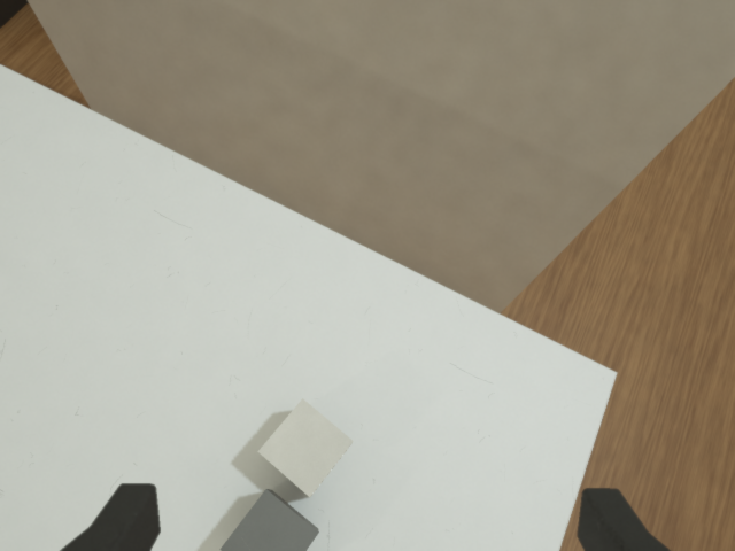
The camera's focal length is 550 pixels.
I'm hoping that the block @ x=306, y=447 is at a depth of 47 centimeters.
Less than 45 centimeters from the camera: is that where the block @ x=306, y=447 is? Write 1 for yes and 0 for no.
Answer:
1
